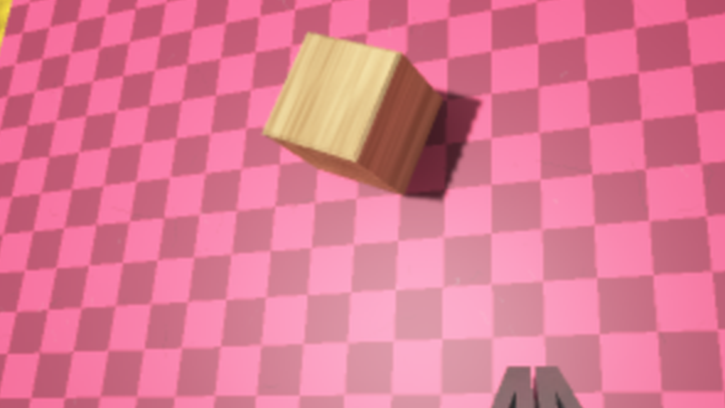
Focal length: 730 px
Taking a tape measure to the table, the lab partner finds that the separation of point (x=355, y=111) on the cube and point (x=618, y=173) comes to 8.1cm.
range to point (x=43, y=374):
29.3cm
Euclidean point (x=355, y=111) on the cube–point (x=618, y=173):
8.1cm
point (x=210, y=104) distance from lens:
29.6cm
